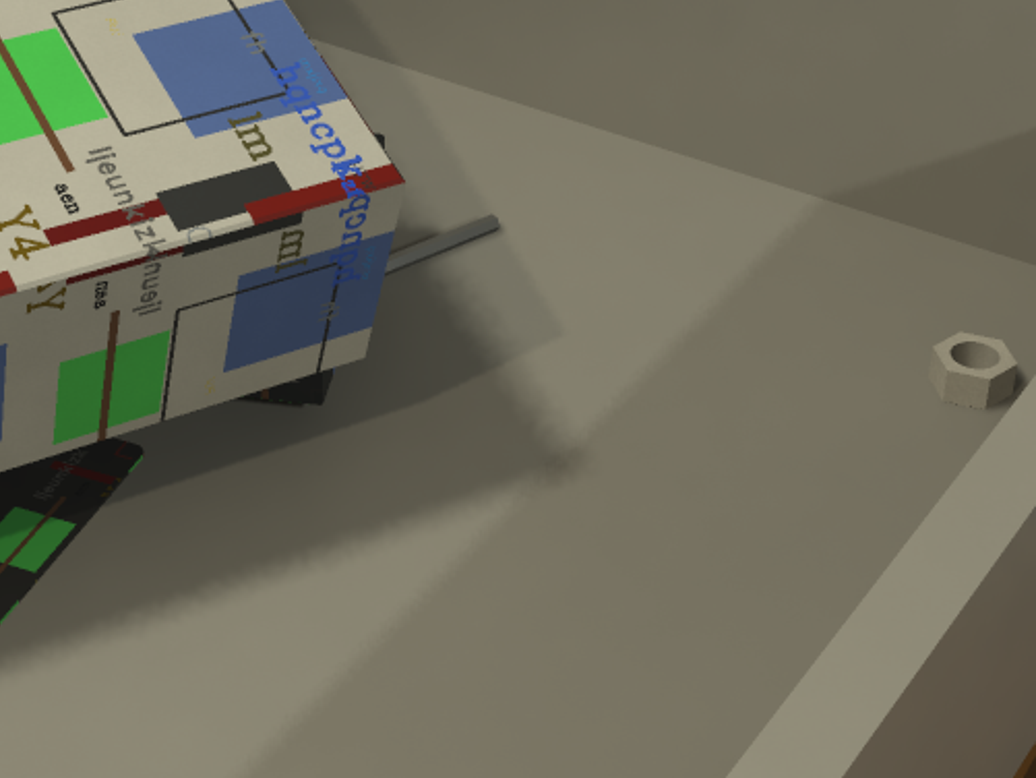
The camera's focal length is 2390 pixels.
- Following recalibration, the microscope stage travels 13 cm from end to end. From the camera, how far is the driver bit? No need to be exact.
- ~58 cm.
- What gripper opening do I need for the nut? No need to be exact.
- ~2 cm.
